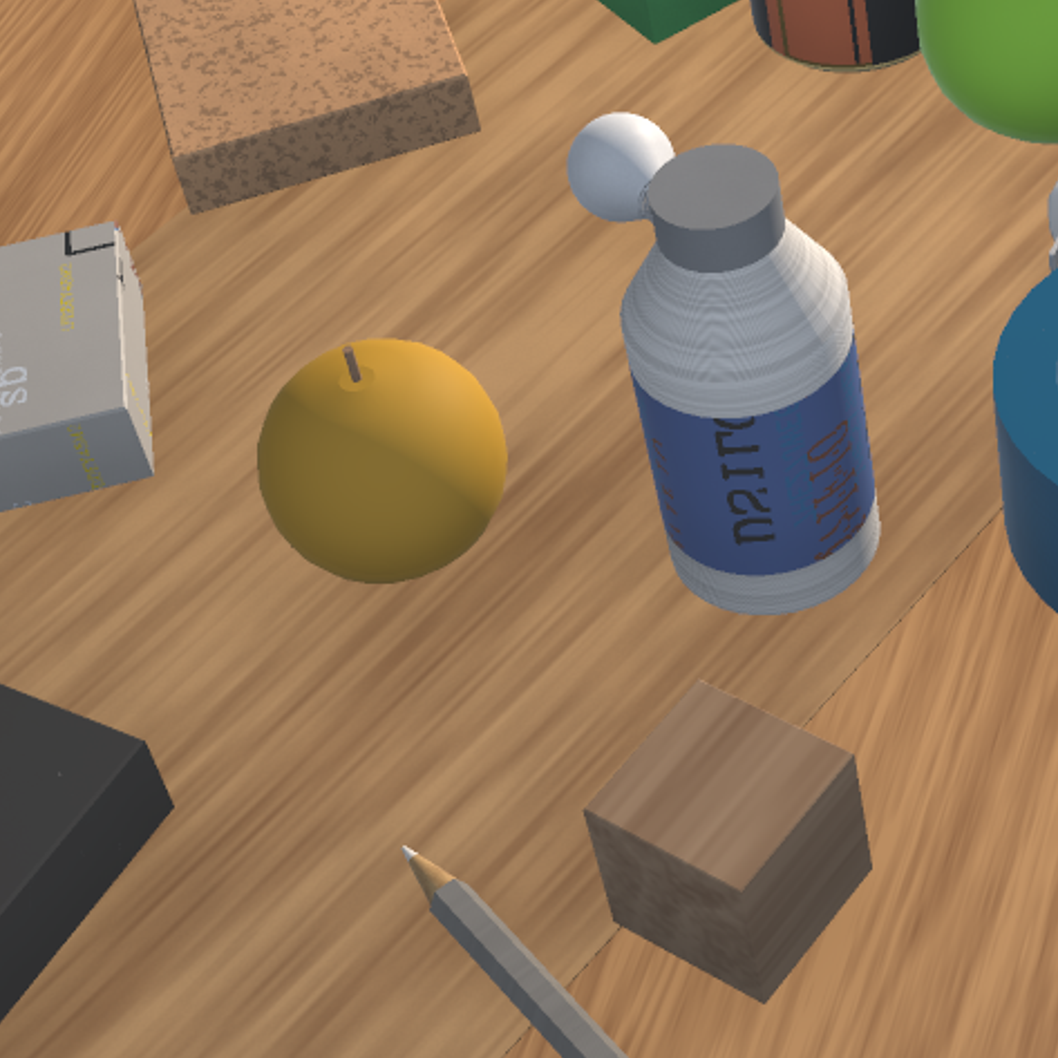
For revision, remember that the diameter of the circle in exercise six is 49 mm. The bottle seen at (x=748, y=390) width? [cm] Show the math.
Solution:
Distance: about 64.4 cm
Opposite edges: (638, 401), (855, 357)
Span in pixels = sqrt((855 - 638)^2 + (401 - 357)^2) = 221 px
Focal length: about 2740 px
Physical span = distance * span in pixels / focal length = 64.4 * 221 / 2740 = 5.2 cm
